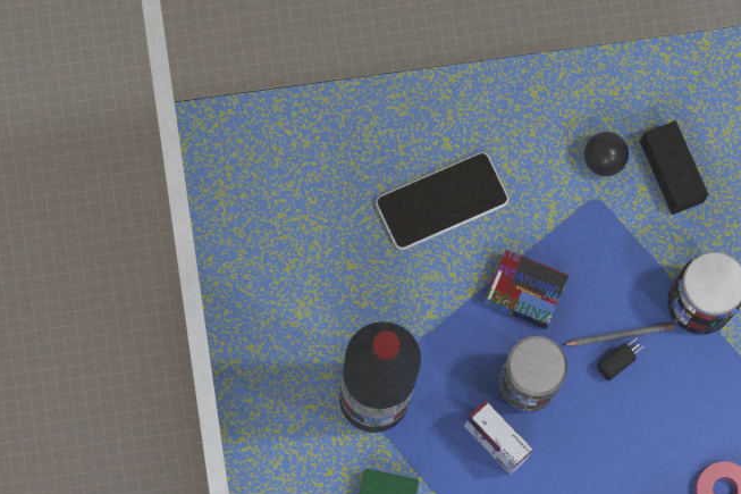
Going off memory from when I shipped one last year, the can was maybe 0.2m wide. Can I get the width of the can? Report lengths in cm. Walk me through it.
Distance from the camera ~ 287.7 cm
Edge pixels: (507, 361), (559, 387)
Size in pixels = sqrt((559 - 507)**2 + (387 - 361)**2) = 58 px
Focal length ~ 2380 px
True size = distance from the camera * size in pixels / focal length = 287.7 * 58 / 2380 = 7.0 cm
